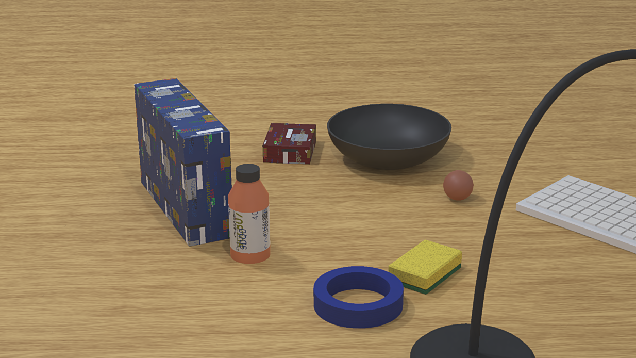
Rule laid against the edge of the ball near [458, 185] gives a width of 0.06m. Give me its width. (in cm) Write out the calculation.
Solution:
Physical size: about 6.0 cm, as given
So the width is 6.0 cm.
